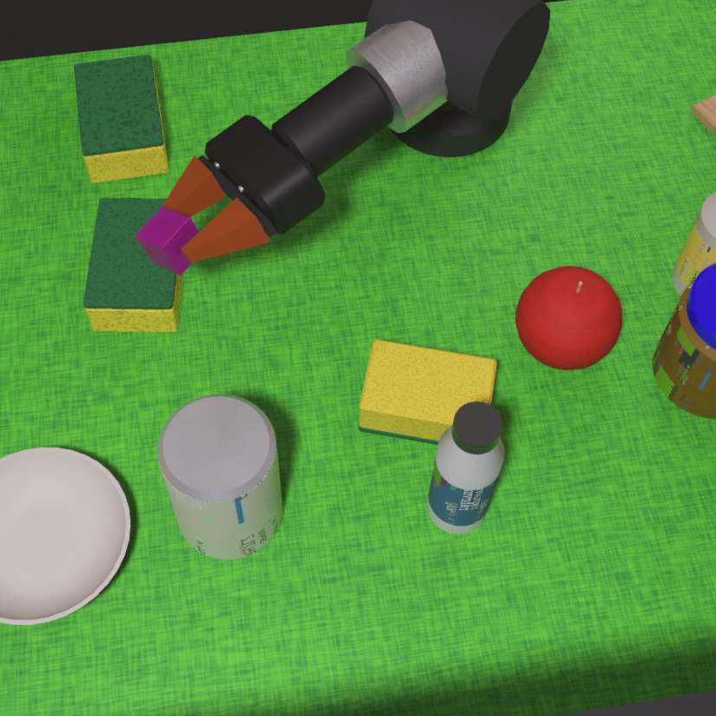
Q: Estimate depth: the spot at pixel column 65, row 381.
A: Approximately 0.821 m.
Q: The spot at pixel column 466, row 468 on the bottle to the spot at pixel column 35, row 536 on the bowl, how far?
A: They're about 0.304 m apart.
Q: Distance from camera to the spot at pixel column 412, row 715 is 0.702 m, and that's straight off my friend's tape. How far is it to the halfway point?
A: That comes to 0.351 m.
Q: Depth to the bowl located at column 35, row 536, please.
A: That's 0.753 m.
